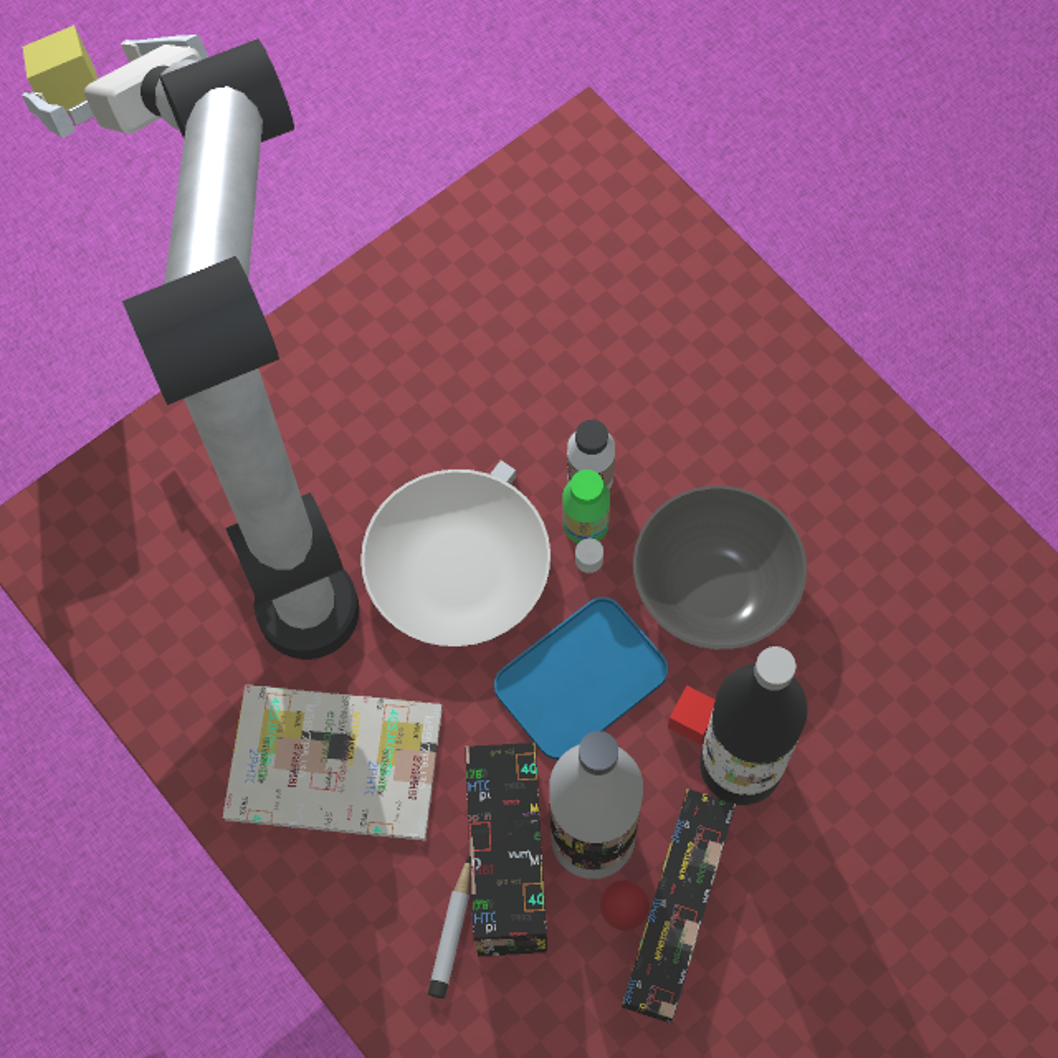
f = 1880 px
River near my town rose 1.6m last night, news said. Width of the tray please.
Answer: 0.14m
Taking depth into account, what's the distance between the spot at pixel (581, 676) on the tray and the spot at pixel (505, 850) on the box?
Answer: 0.22m
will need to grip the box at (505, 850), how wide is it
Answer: 0.06m
